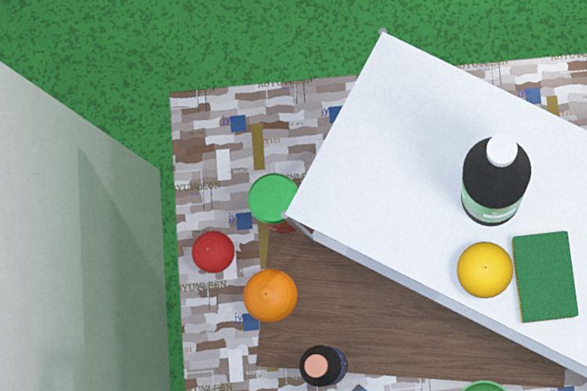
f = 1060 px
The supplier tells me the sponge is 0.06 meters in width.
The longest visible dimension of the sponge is 0.09 meters.
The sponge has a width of 0.06 meters.
